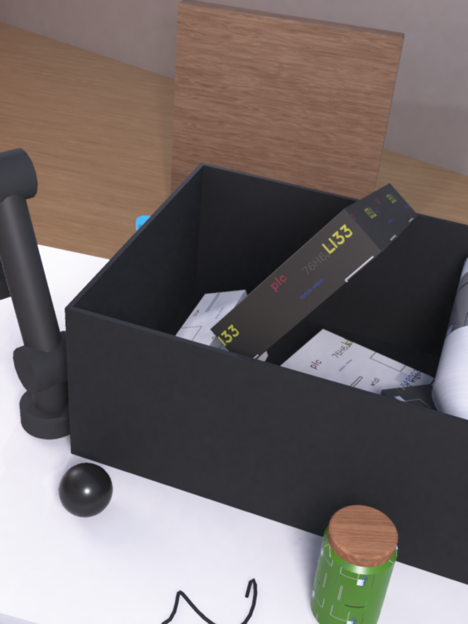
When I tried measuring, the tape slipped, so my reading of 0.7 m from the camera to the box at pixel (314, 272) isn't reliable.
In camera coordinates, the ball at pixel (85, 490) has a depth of 0.955 m.
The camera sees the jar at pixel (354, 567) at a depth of 0.828 m.
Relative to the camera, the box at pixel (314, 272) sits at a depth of 0.901 m.
